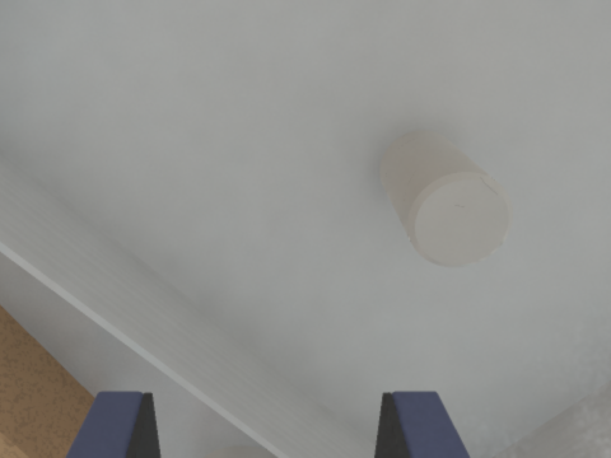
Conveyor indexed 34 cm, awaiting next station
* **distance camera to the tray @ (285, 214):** 16.4 cm
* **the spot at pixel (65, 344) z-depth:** 18.4 cm
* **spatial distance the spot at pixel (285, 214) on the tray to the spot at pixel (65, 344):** 9.5 cm
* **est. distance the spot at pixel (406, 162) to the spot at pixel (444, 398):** 9.9 cm
